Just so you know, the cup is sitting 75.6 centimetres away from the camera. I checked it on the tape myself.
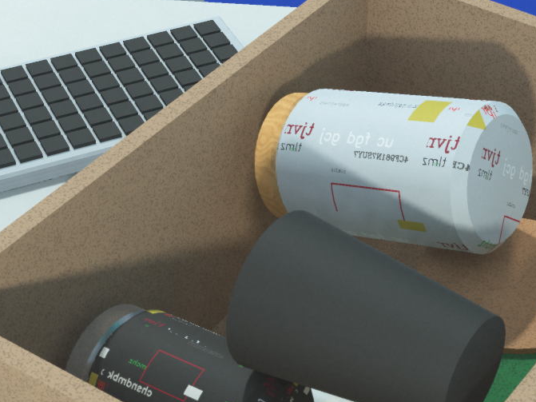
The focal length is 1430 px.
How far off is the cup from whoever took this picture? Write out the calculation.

Distance from the camera ~ 75.6 cm (your figure)
There's nothing to calculate: the depth is 75.6 cm.
